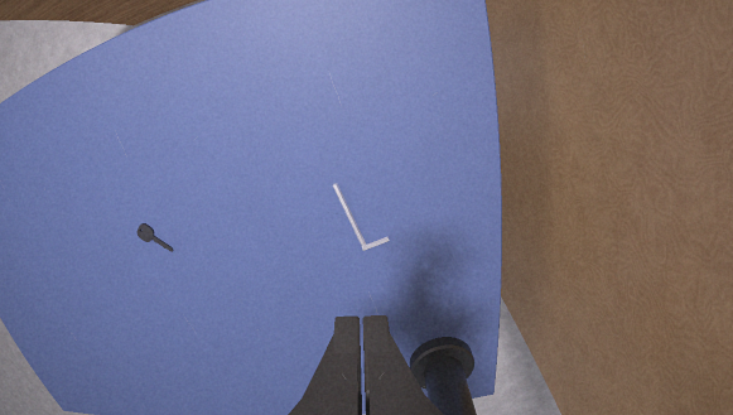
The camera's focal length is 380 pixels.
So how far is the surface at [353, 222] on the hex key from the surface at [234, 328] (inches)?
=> ~8.8in
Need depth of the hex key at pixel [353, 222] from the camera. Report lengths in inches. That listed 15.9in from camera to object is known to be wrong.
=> ~16.2in
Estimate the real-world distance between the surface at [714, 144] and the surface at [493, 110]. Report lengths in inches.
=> ~8.9in
